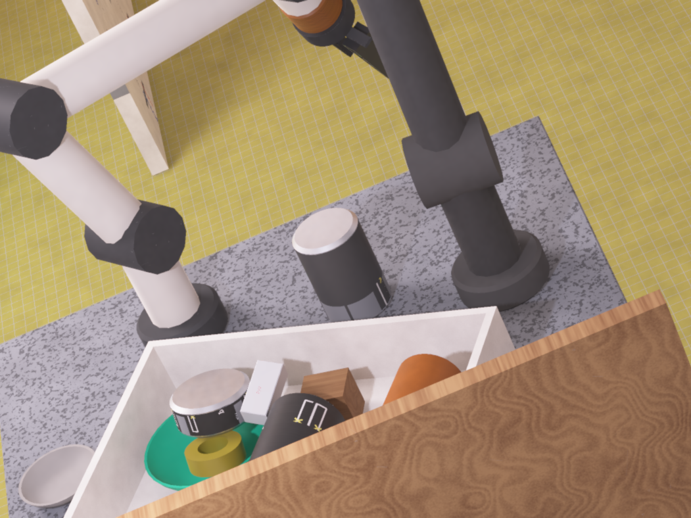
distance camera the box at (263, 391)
2.58 m
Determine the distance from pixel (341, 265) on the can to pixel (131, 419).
0.27 m
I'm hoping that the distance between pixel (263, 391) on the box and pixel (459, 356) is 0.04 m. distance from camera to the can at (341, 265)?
2.68 m
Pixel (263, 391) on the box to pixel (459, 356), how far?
0.2 m
